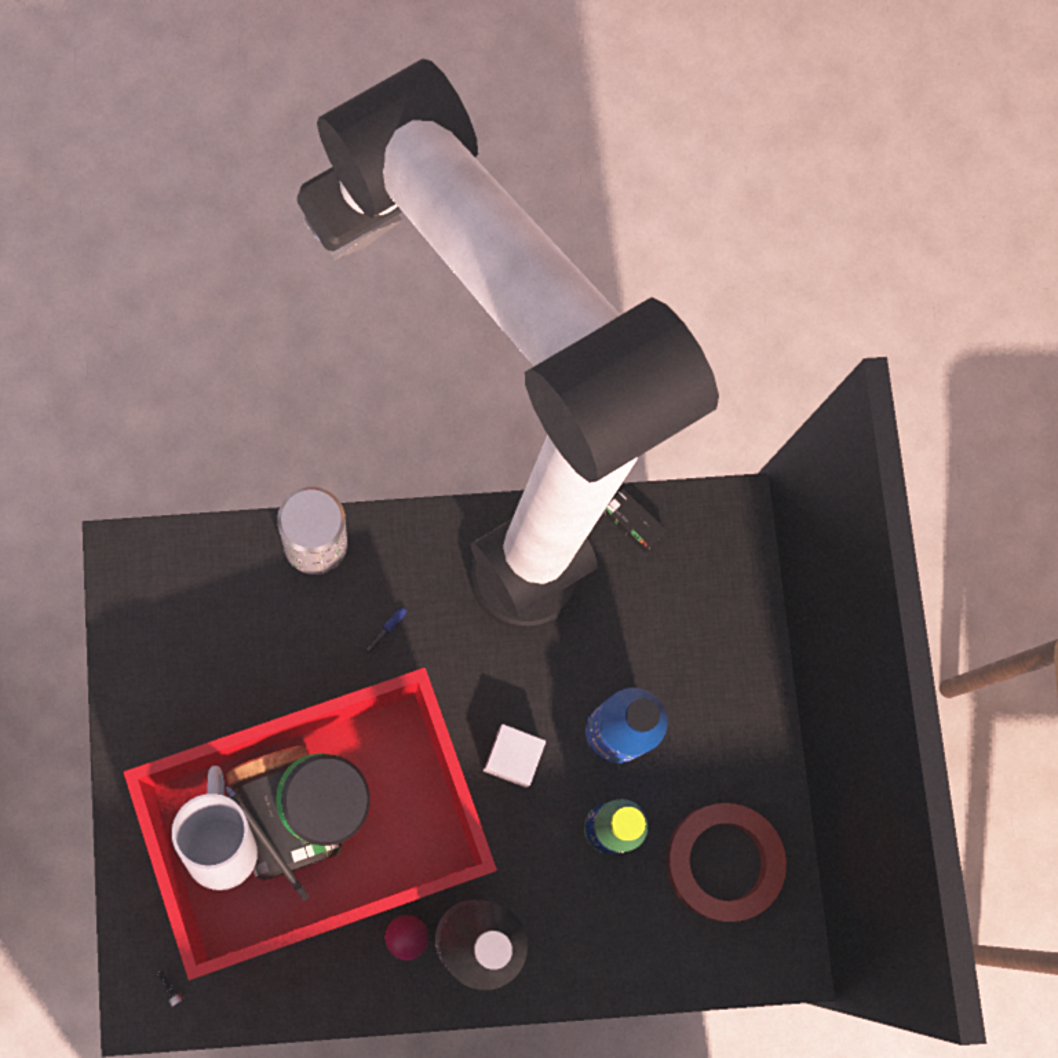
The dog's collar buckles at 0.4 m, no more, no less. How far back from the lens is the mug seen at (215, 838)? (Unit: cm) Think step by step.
Real span ~ 7.1 cm
Endpoints: (177, 851), (244, 815)
Span in pixels = sqrt((244 - 177)**2 + (851 - 815)**2) = 76 px
Focal length ~ 1650 px
Depth = focal length * real span / span in pixels = 1650 * 7.1 / 76 = 154.1 cm
